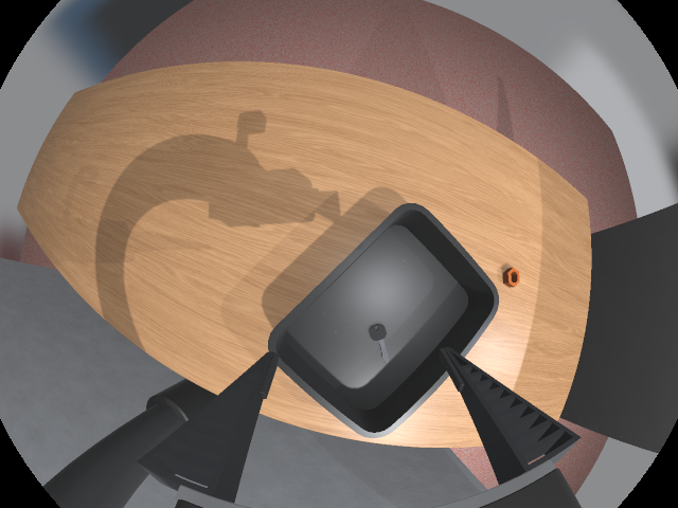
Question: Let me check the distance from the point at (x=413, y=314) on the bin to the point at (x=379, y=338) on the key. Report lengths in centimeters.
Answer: 5.2 cm

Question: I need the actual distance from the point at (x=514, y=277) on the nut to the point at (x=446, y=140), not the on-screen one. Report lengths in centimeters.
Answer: 24.5 cm

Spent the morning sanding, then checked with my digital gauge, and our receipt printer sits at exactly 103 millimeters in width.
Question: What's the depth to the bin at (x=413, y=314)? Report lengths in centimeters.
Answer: 27.5 cm

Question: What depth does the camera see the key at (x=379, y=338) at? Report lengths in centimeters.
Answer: 26.5 cm

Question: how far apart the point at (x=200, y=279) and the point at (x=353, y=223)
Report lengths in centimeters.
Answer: 21.4 cm

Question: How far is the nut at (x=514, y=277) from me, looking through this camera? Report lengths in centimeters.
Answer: 28.7 cm

